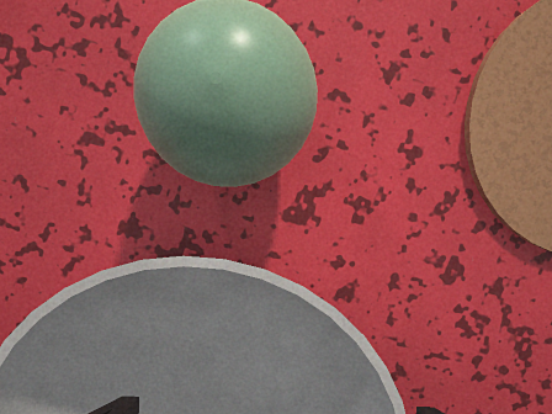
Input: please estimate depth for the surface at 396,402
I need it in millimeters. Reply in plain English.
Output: The depth of the surface at 396,402 is 117 mm.
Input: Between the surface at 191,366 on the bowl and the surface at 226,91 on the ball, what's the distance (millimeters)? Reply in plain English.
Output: The vector from the surface at 191,366 on the bowl to the surface at 226,91 on the ball has a length of 107 mm.
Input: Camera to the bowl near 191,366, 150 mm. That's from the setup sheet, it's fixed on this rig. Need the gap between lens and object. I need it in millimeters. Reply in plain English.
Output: The bowl near 191,366 has a depth from the camera of 150 mm.
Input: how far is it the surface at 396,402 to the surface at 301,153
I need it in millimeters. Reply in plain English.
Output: Going straight from the surface at 396,402 to the surface at 301,153 covers 86 mm.
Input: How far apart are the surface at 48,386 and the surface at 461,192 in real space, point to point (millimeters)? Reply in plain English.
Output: The surface at 48,386 and the surface at 461,192 are 159 mm apart.
